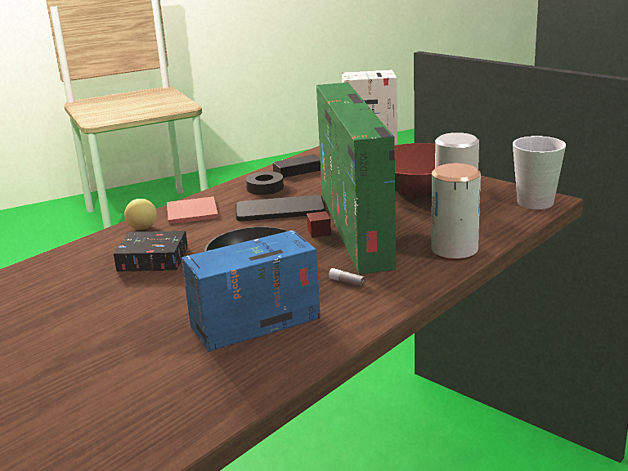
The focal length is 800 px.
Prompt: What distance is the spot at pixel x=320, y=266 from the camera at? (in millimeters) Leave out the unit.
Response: 1114

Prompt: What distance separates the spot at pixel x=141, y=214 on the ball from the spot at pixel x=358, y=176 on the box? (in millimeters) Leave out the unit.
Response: 385

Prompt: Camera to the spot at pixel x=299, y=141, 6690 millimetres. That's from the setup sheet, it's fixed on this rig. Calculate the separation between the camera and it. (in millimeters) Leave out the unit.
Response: 6690

